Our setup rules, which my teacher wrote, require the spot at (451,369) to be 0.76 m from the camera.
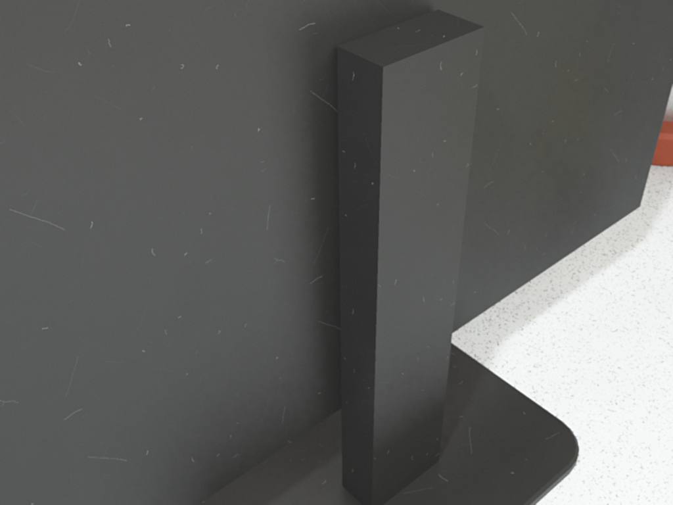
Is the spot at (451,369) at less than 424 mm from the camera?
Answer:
No
